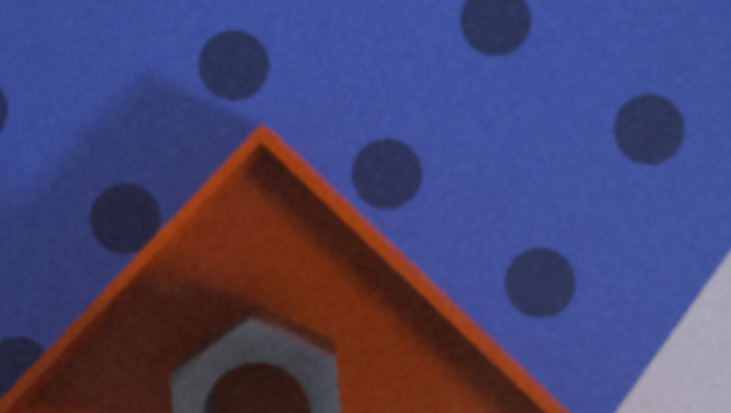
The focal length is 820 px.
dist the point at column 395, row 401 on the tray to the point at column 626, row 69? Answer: About 3.4 in apart.
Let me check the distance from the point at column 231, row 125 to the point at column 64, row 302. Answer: Roughly 2.1 in in a straight line.
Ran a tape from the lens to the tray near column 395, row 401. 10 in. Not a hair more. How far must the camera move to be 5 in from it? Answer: It works out to 5 in.
